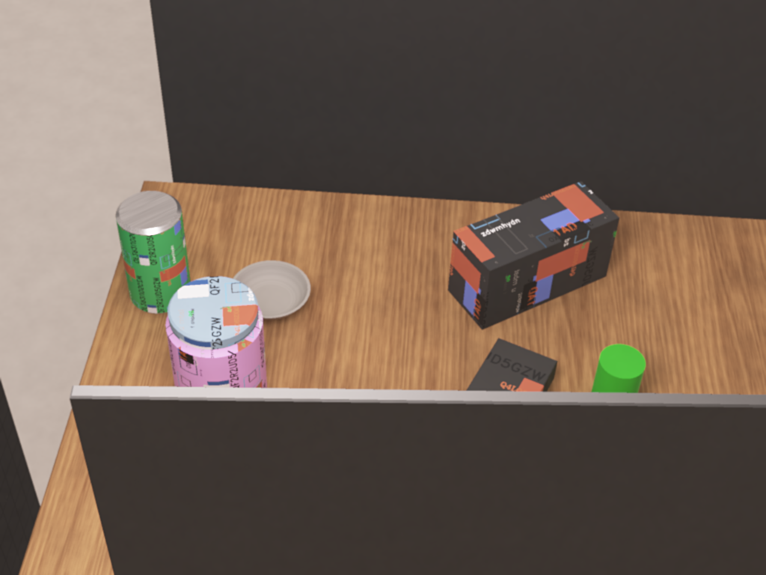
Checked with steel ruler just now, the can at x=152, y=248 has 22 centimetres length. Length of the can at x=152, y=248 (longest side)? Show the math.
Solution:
Real span ~ 22.0 cm (as stated)
There's nothing to calculate: the length is 22.0 cm.
